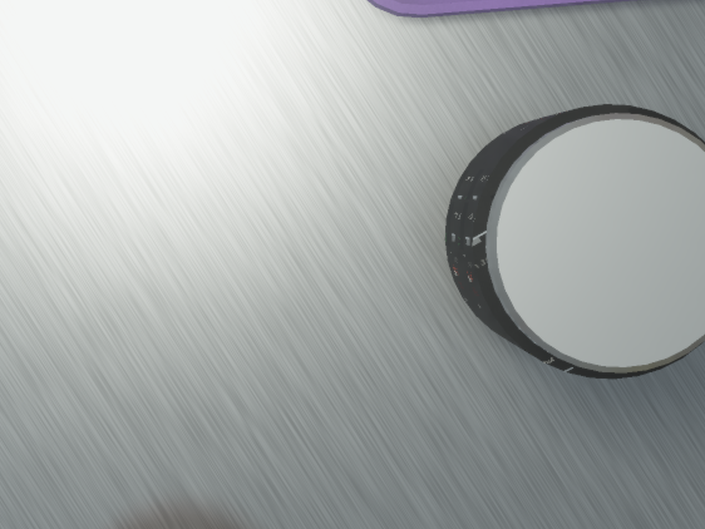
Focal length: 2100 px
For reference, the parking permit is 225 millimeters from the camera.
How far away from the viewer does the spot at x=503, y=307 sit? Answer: 677 millimeters
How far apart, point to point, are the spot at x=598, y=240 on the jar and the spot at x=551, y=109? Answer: 136 millimeters
